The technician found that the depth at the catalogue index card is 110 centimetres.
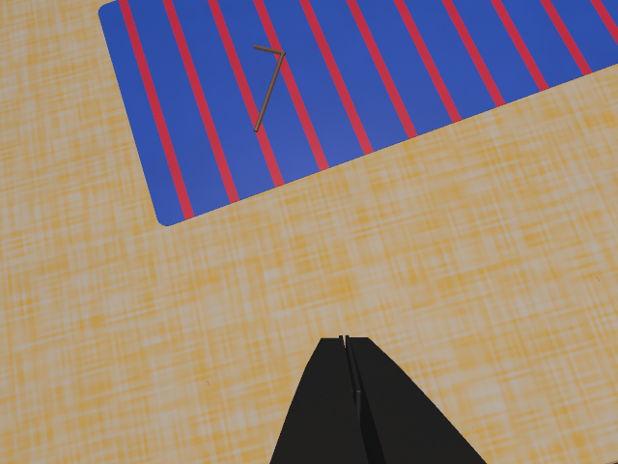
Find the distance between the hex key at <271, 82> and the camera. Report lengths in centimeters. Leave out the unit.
42.2
